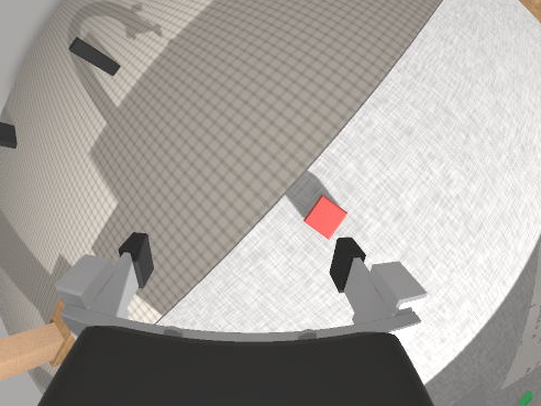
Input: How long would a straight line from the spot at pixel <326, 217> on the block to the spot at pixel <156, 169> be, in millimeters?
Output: Straight line: 988 mm.
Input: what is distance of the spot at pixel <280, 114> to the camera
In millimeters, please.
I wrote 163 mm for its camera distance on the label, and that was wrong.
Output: Roughly 871 mm.
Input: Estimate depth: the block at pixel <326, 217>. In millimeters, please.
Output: About 168 mm from the camera.
